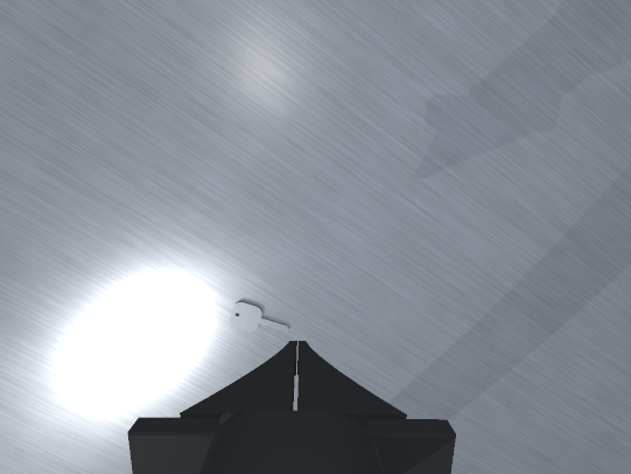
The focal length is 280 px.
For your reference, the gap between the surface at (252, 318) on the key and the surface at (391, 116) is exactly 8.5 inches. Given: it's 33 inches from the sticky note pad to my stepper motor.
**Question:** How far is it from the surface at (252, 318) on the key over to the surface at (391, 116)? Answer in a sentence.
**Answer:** A straight line from the surface at (252, 318) on the key to the surface at (391, 116) would be 8.5 inches long.

